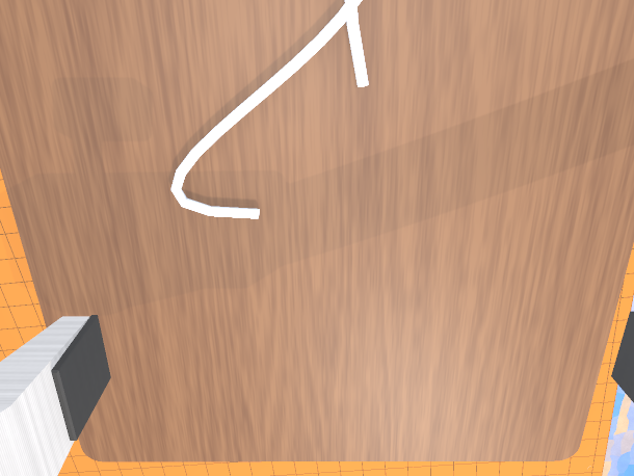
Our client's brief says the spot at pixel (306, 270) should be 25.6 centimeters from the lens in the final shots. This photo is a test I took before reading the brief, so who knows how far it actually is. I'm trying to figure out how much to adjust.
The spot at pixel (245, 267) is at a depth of 34 centimeters.
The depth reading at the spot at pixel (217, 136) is 29.5 centimeters.
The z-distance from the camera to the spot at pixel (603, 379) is 38.6 centimeters.
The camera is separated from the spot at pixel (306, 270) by 34.1 centimeters.
